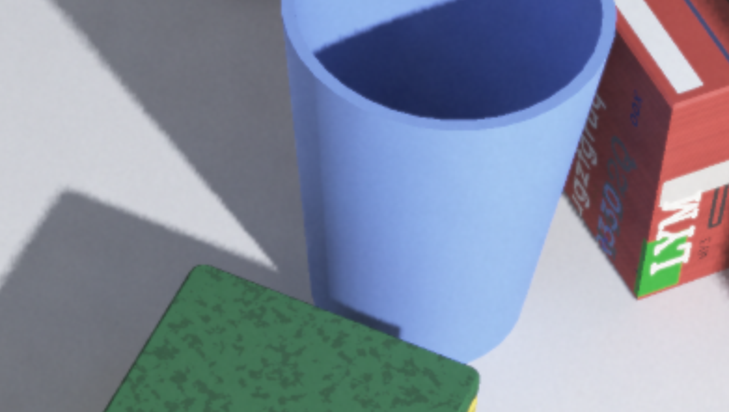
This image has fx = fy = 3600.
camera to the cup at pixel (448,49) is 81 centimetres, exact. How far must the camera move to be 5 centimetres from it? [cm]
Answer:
76 centimetres.
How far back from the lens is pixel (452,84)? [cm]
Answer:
82 centimetres.
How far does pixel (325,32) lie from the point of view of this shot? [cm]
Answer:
79 centimetres.
